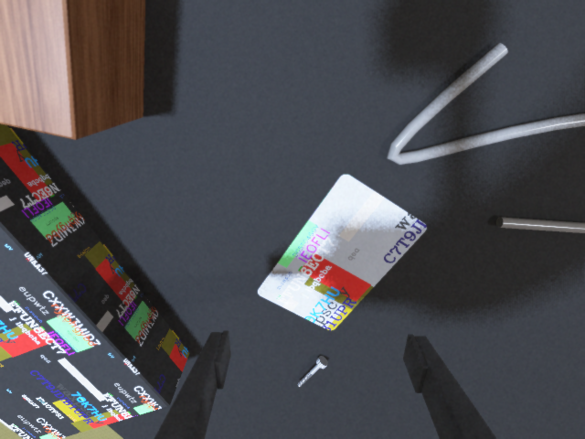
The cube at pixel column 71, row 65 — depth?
9.2 centimeters
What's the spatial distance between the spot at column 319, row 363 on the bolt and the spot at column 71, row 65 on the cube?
19.1 centimeters
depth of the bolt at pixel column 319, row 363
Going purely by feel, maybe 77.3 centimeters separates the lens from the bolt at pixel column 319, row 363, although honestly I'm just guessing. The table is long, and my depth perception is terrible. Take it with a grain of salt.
20.2 centimeters
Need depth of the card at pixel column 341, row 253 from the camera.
17.4 centimeters
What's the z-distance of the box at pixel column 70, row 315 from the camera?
14.7 centimeters
